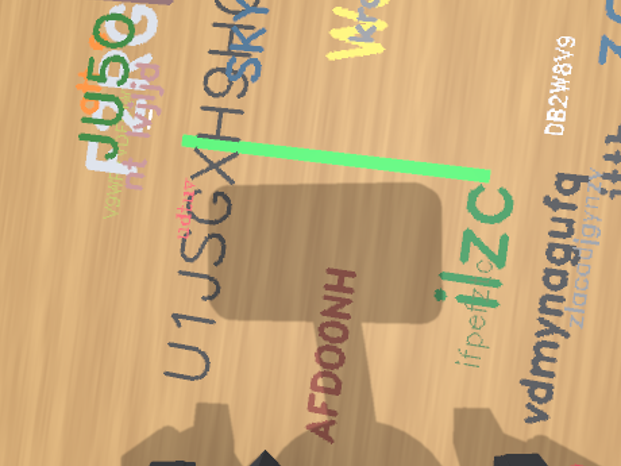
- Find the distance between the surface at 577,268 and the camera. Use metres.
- 0.186 metres.
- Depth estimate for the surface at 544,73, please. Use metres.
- The surface at 544,73 sits about 0.185 metres away.
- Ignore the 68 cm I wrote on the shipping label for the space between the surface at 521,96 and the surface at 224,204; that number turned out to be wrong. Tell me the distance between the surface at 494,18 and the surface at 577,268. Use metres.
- Looks like 0.084 metres.
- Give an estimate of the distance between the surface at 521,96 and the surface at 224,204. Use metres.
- 0.104 metres
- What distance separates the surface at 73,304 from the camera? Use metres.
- About 0.201 metres from the camera.
